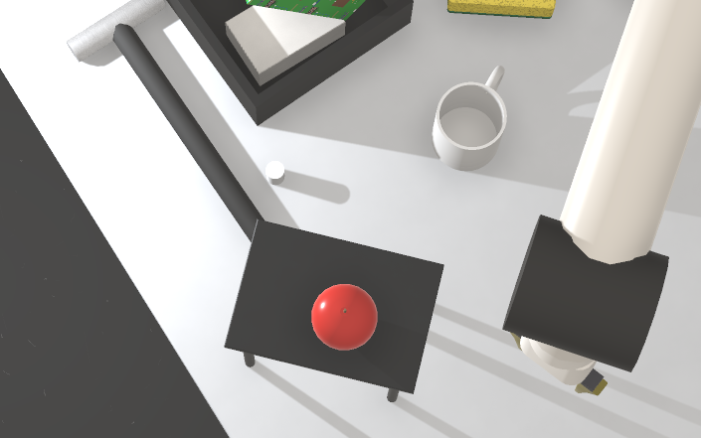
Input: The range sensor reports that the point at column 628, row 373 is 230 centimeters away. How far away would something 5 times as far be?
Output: 1150 centimeters
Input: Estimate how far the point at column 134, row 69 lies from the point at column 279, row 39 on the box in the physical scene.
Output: ~16 centimeters
